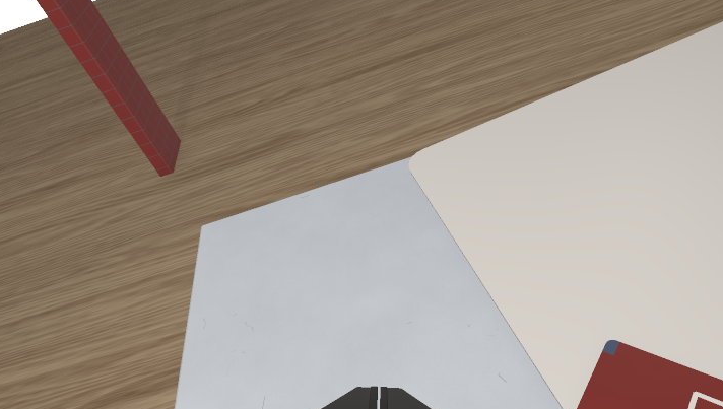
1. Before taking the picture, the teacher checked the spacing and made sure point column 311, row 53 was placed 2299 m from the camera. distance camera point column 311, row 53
That 2299 m doesn't fit this picture. I'd estimate 2299 mm.
